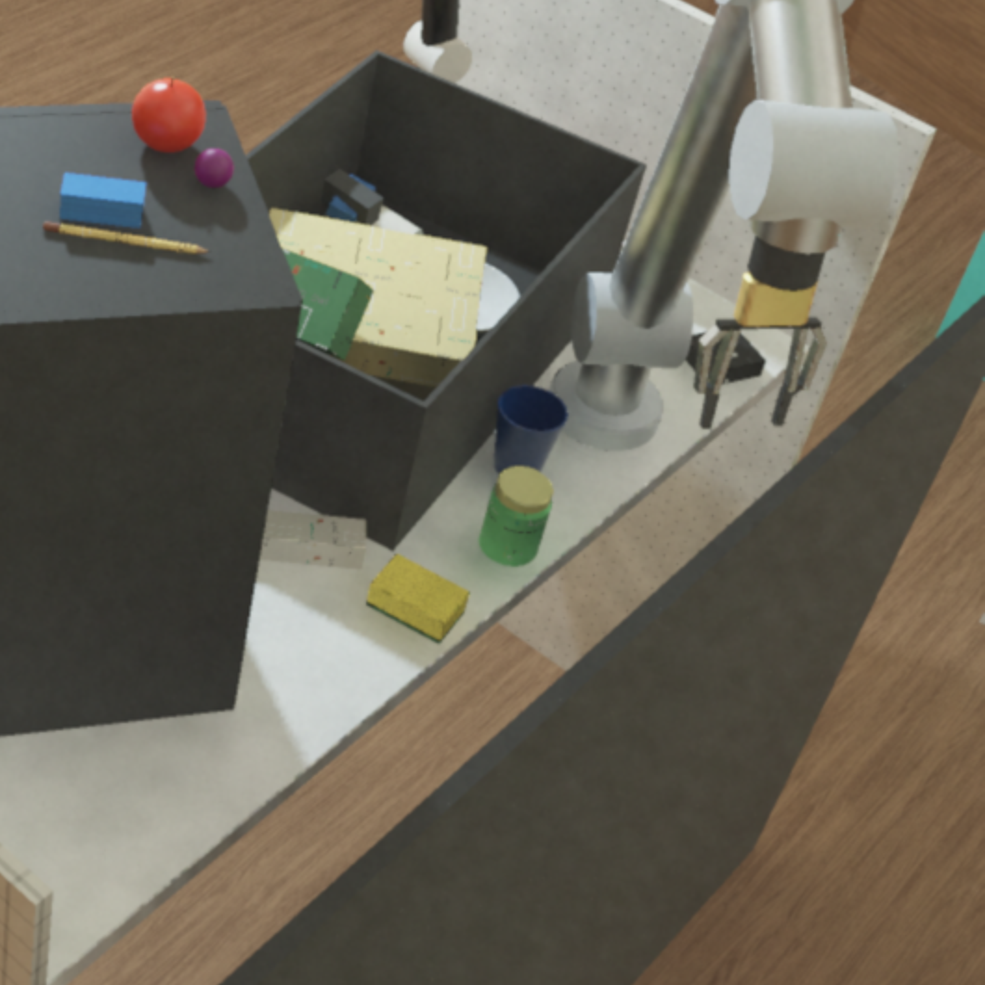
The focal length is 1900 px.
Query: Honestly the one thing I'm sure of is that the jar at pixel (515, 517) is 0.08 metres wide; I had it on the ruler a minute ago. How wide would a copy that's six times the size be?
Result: 0.48 metres
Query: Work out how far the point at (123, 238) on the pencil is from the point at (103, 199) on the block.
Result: 0.05 metres
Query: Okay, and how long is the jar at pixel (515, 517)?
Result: 0.13 metres
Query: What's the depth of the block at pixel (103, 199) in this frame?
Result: 1.94 metres
